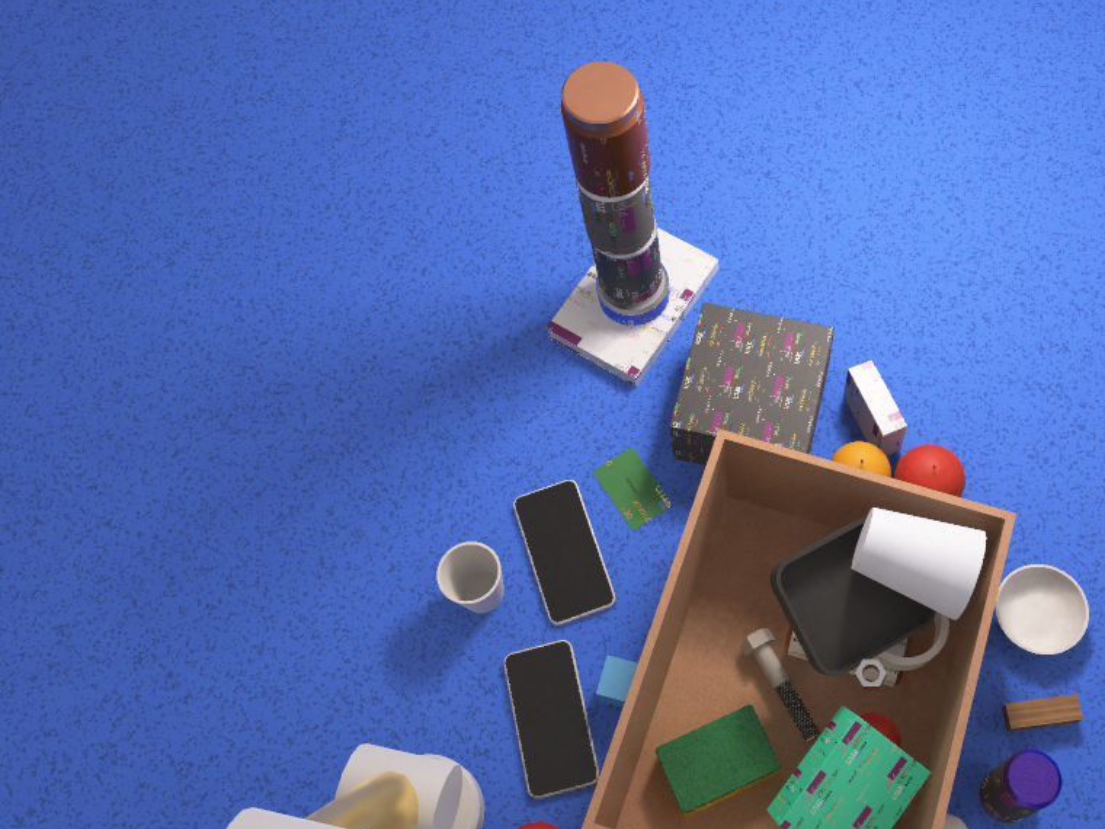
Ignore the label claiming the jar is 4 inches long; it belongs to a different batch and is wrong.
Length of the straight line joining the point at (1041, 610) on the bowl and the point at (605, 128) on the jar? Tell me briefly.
My estimate is 27 inches.
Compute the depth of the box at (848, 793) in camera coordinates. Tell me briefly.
I'd estimate 46 inches.
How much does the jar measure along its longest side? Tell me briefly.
It's 5 inches long.
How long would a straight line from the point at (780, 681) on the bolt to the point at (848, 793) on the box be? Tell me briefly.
It's about 6 inches.
